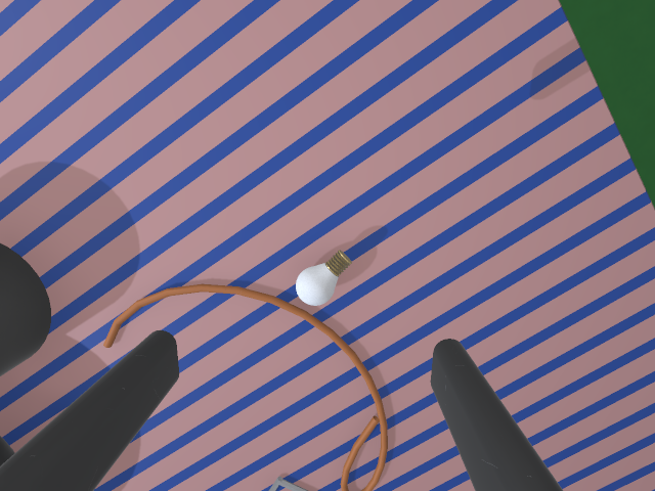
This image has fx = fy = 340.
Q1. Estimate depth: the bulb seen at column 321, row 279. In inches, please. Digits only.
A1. 7.9

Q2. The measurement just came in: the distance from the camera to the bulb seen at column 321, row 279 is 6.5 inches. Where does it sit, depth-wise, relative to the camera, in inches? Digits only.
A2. 6.5

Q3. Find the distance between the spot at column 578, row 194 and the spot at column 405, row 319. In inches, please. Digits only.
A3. 4.3

